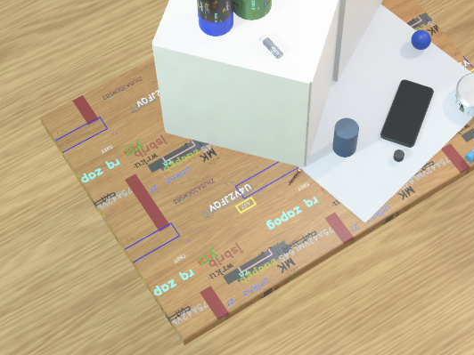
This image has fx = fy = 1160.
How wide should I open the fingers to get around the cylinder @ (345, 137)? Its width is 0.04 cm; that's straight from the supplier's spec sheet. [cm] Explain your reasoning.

0.04 cm can't be right, so I'll go by the picture.
Distance ≈ 214.8 cm
Endpoints: (333, 136), (356, 139)
Apparent size = √((356 - 333)² + (139 - 136)²) = 23 px
Actual size = distance × apparent size / focal length = 214.8 × 23 / 1160 = 4.3 cm
